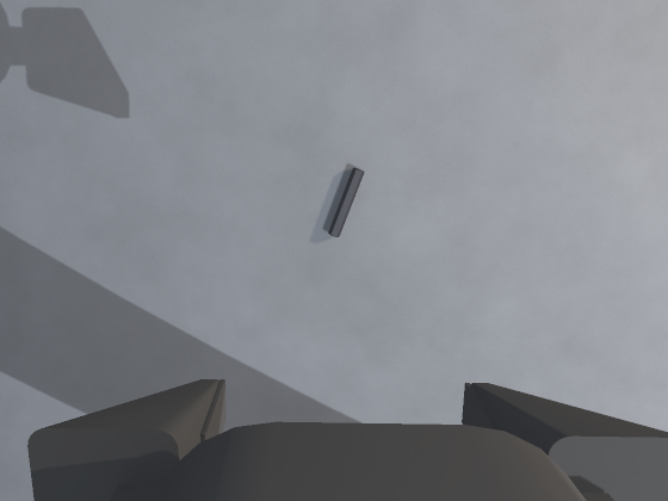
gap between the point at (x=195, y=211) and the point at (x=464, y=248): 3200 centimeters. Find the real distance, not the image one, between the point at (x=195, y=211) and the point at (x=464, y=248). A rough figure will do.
That 3200 centimeters doesn't fit this picture. I'd estimate 15 centimeters.
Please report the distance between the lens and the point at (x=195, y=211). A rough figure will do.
29 centimeters
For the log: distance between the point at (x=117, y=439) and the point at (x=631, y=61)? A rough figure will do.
29 centimeters
